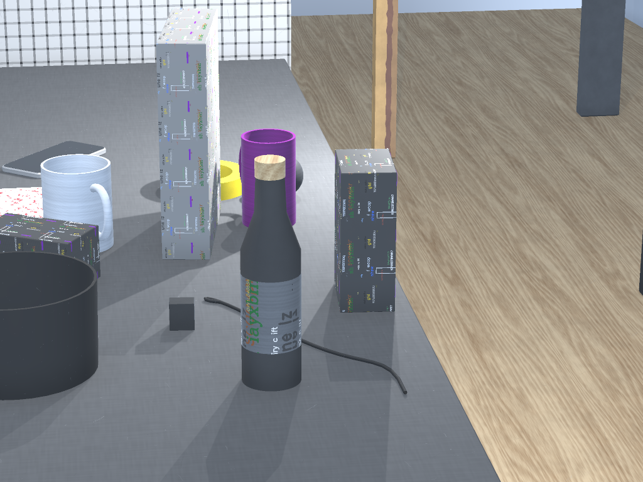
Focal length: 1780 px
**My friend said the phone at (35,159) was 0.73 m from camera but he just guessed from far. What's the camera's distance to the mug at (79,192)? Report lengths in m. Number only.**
2.11

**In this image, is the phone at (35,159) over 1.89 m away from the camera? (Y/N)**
Y

